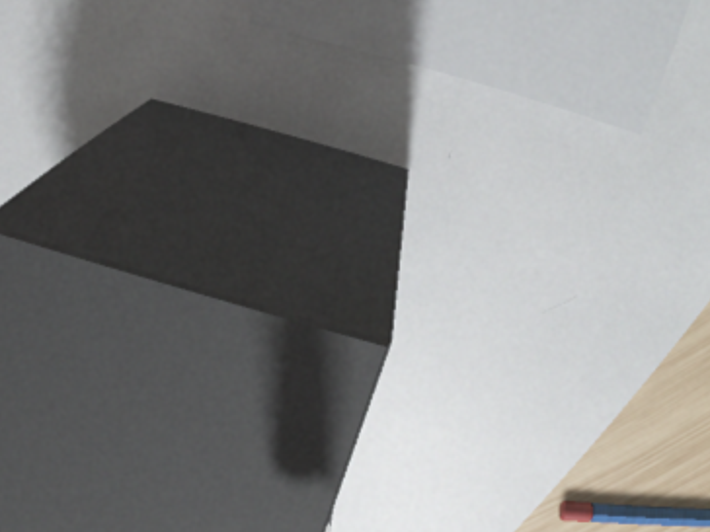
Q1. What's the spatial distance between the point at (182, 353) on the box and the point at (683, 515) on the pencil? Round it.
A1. Approx. 0.21m.

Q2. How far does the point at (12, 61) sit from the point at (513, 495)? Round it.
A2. Approx. 0.22m.

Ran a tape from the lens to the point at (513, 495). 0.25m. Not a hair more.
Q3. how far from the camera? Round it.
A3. 0.25m.

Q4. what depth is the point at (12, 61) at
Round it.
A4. Approx. 0.2m.

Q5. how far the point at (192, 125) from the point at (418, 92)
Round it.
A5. Approx. 0.06m.

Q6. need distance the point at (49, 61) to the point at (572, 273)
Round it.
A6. Approx. 0.17m.

